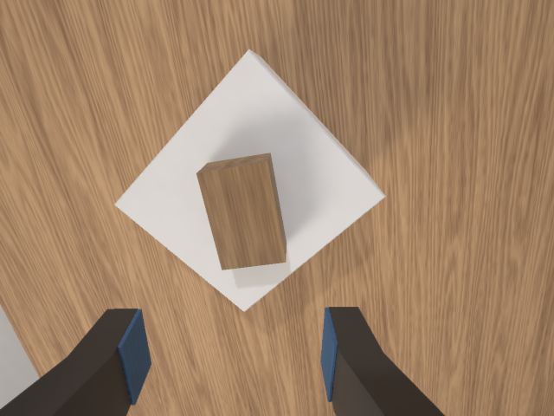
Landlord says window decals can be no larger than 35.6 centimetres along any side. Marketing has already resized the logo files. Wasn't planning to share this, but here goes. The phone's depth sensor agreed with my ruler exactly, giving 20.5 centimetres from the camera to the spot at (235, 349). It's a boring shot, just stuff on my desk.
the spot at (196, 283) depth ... 18.9 centimetres
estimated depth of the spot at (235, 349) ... 20.5 centimetres
